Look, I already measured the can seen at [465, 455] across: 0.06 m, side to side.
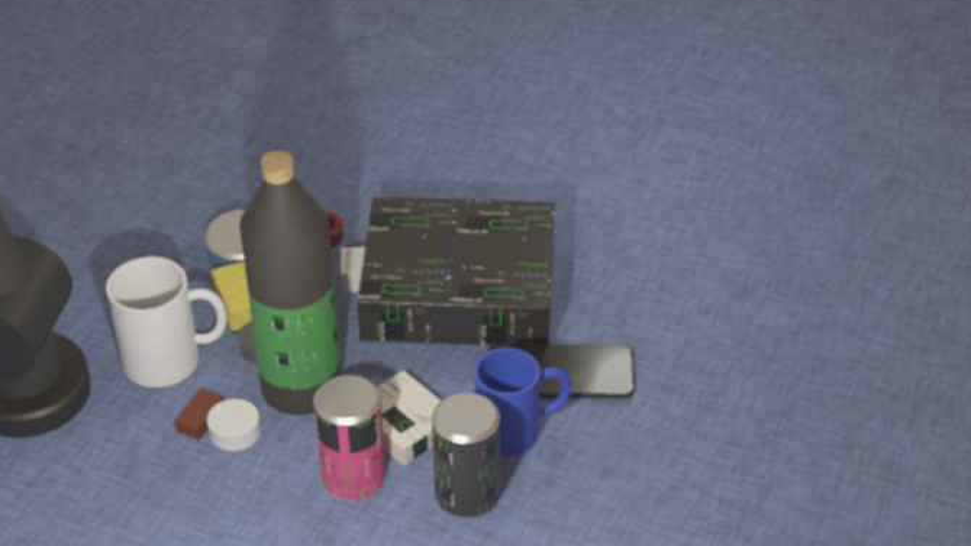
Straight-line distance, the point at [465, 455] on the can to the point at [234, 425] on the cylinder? 0.26 m
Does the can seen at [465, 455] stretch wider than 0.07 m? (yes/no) no
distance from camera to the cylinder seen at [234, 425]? 1.85 m
